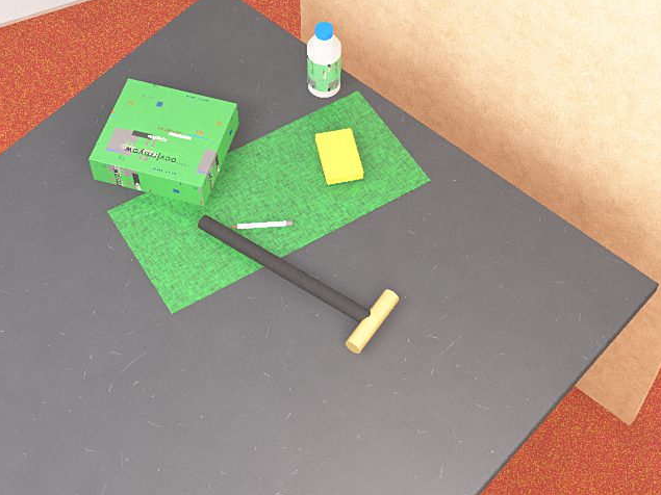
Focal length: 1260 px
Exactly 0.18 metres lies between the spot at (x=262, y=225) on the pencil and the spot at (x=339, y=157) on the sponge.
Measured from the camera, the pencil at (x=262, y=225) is 2.08 metres away.
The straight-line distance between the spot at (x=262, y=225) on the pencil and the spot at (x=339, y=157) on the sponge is 0.18 metres.
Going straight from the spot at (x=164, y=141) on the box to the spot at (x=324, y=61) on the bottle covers 0.31 metres.
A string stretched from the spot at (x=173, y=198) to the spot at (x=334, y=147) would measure 0.29 metres.
